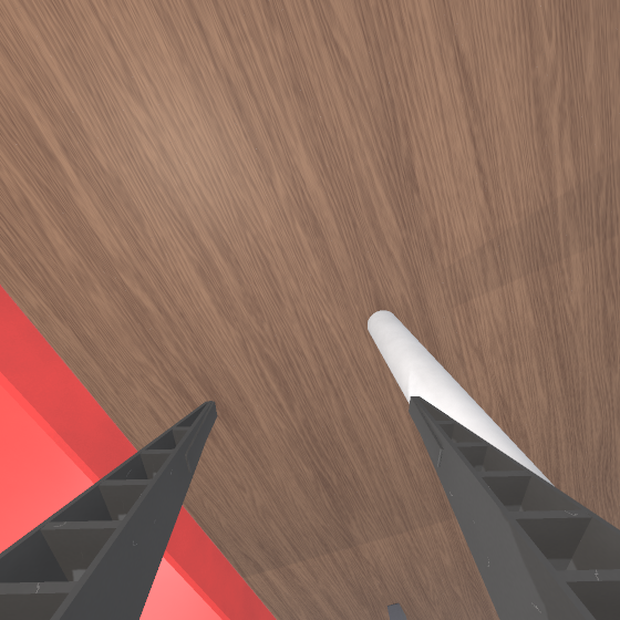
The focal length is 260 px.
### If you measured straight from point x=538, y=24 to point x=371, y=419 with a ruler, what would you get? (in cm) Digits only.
108.8

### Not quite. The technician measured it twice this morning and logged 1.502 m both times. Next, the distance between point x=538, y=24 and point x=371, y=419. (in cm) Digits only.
150.2

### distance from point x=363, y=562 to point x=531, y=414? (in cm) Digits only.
131.5

